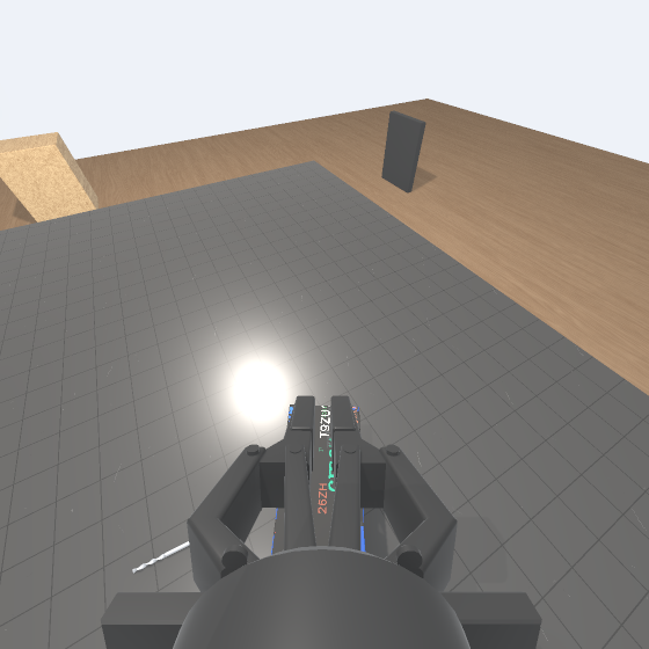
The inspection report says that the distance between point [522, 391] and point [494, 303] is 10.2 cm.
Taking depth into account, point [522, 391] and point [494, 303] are 10.2 cm apart.
